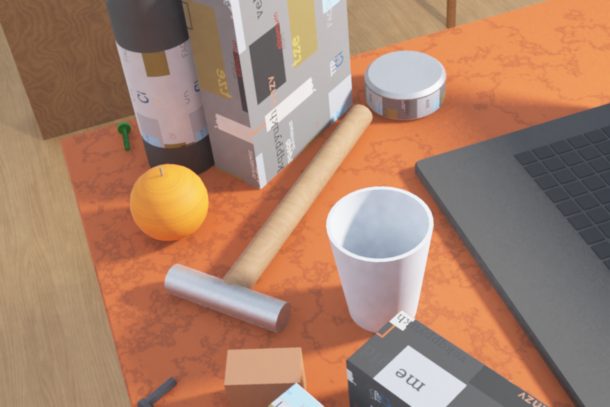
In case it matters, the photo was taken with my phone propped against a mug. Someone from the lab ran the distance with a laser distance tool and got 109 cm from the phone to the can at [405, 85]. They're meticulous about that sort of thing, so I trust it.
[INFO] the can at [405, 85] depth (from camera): 109 cm
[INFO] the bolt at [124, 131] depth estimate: 112 cm
